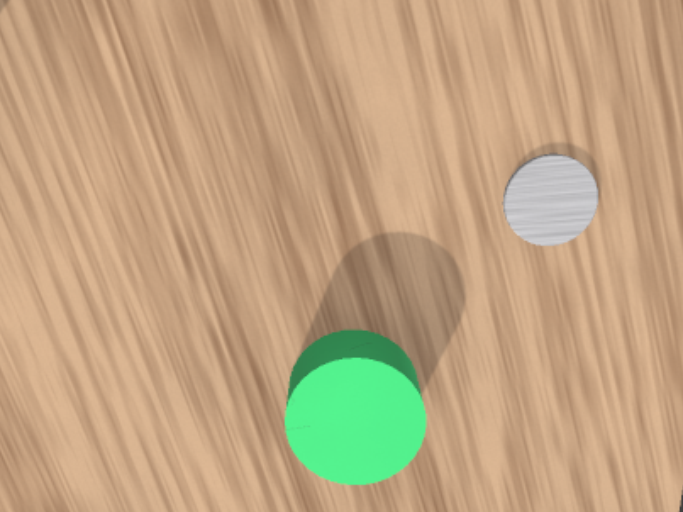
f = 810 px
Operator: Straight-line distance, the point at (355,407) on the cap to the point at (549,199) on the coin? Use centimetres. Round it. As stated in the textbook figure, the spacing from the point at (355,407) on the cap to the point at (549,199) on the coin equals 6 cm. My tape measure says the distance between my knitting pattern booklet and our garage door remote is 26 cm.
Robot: 6 cm
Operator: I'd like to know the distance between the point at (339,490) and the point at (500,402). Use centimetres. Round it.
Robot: 4 cm
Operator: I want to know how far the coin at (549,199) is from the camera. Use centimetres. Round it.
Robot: 17 cm
